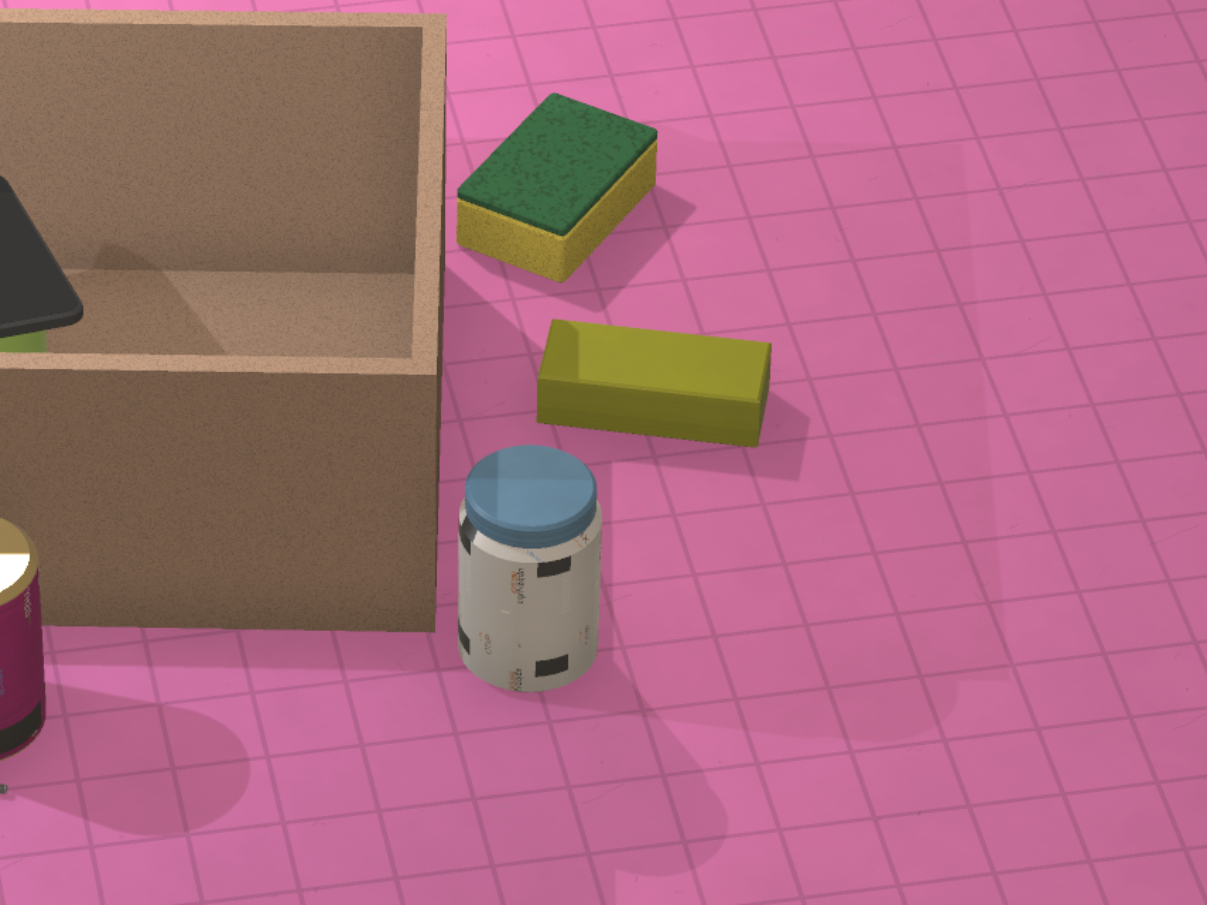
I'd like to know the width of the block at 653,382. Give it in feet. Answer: Probably around 0.2 ft.
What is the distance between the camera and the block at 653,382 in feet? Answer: Approximately 9.8 ft.
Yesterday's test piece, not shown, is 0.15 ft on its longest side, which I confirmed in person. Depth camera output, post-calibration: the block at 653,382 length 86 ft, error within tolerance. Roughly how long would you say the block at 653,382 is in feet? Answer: It looks closer to 0.4 ft, so I'd double-check that 86 ft.
